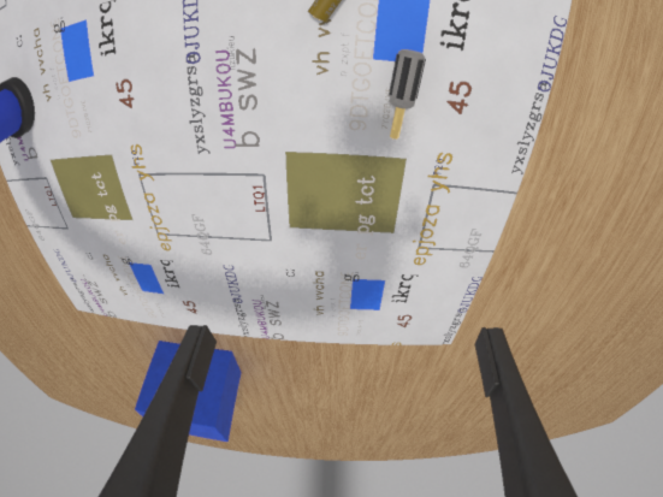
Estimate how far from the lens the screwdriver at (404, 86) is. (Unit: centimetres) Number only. 28.2
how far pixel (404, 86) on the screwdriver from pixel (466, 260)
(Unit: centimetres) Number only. 27.5
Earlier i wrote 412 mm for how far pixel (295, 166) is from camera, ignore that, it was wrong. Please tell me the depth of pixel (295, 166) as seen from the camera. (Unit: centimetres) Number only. 37.7
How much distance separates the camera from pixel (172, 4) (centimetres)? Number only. 25.4
